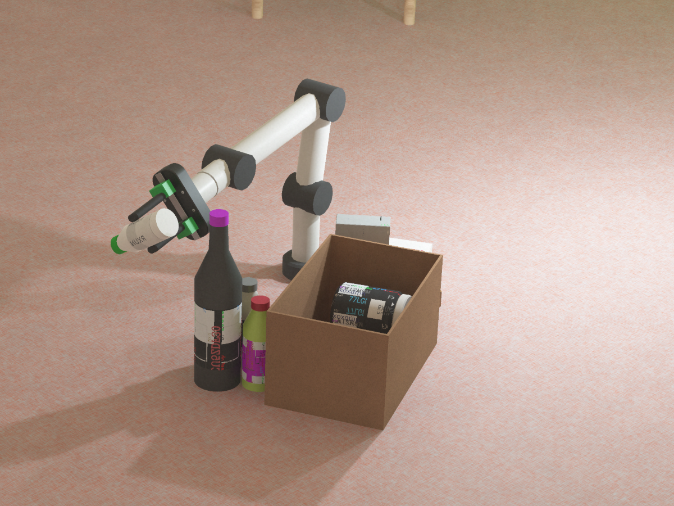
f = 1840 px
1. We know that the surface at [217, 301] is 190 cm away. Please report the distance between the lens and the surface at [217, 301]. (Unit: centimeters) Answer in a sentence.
In camera coordinates, the surface at [217, 301] has a depth of 190 centimeters.
